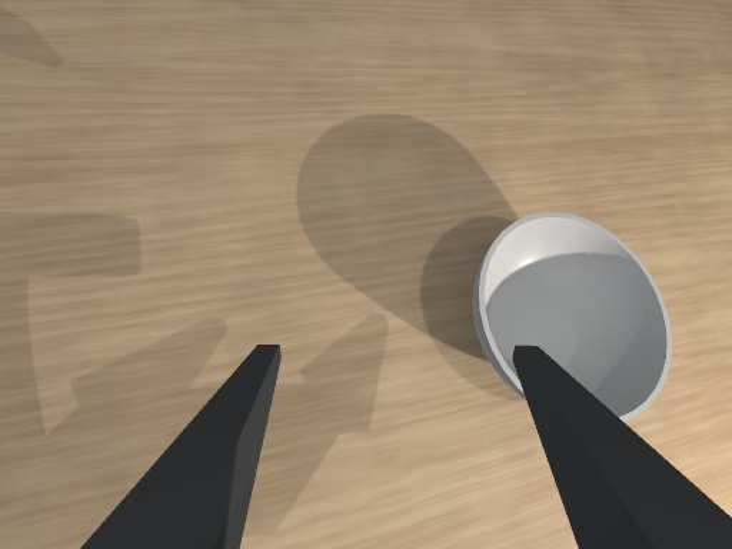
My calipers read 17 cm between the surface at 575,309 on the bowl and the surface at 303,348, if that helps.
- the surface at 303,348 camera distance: 20.6 cm
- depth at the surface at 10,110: 21.2 cm
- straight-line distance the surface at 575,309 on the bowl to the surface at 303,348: 17 cm
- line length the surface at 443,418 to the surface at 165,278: 16.6 cm
